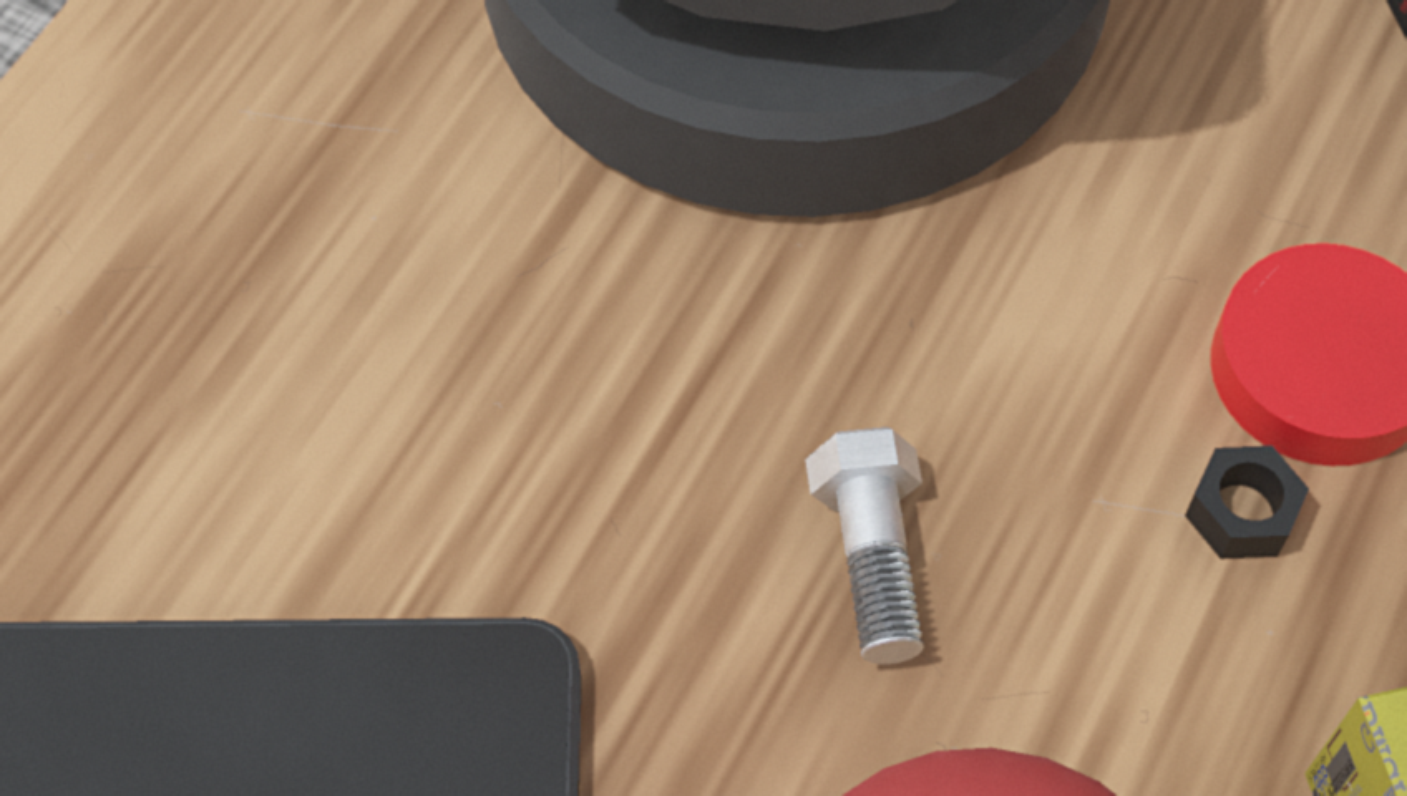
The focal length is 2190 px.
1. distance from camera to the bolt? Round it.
41 centimeters
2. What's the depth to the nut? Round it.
43 centimeters
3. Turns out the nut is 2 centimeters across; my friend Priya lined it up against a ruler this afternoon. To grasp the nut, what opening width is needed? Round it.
2 centimeters
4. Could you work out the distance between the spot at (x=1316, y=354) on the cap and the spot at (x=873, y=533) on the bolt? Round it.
10 centimeters
